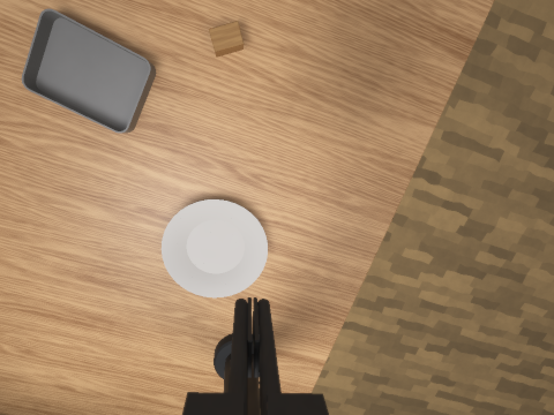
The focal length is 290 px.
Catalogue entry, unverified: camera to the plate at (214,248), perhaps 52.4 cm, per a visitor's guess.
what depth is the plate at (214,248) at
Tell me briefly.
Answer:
I'd say 43.7 cm.
